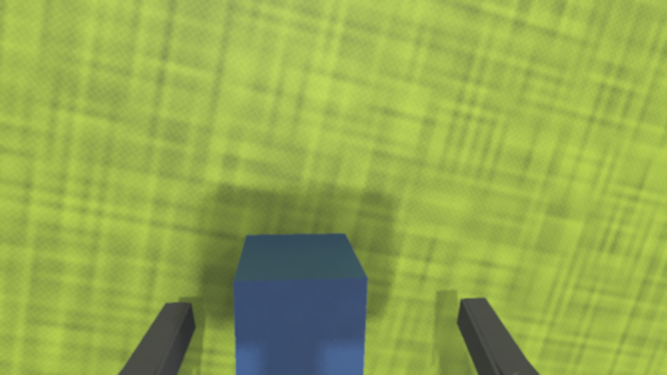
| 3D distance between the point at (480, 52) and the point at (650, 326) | 5.1 inches |
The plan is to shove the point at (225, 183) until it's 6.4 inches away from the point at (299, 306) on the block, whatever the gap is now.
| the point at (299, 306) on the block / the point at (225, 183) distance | 2 inches |
